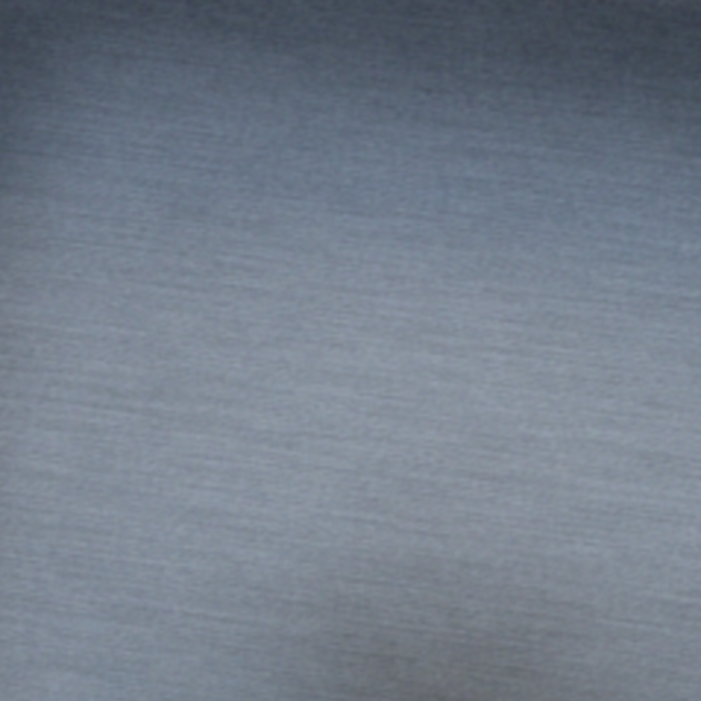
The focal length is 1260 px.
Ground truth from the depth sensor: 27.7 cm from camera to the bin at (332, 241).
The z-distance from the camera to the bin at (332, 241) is 27.7 cm.
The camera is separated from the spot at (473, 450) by 26.6 cm.
